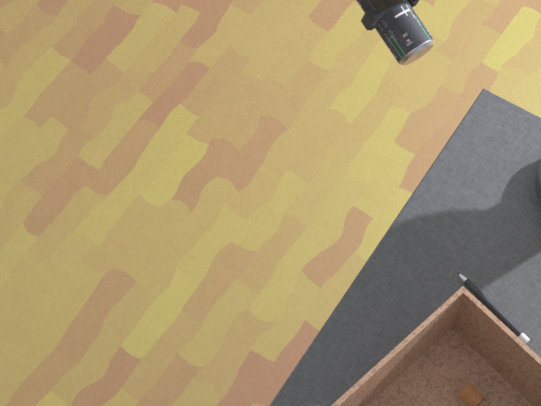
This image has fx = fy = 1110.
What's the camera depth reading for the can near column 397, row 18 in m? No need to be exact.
1.4 meters
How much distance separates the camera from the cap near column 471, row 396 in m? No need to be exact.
1.4 meters
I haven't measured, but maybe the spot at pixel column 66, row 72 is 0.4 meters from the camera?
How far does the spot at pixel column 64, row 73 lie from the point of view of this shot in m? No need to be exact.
2.5 meters
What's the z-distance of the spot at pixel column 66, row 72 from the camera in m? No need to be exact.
2.5 meters
